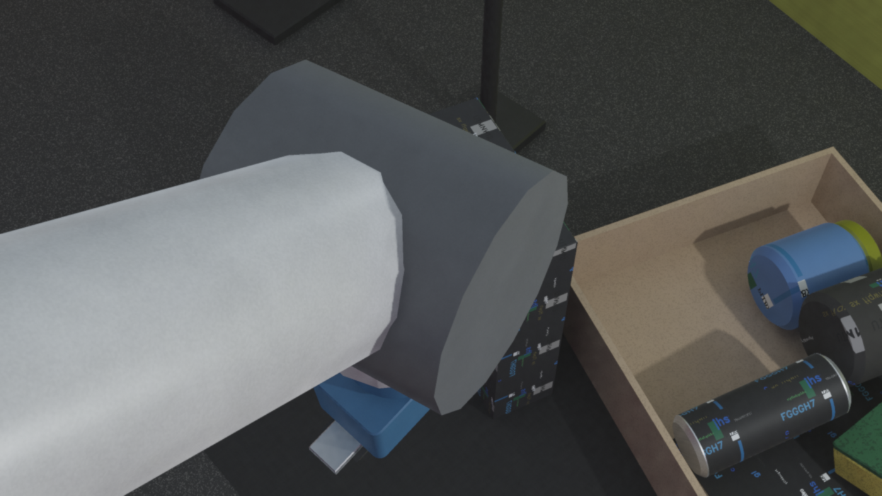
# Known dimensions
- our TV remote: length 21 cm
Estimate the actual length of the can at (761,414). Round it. 14 cm
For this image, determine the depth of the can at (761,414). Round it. 85 cm
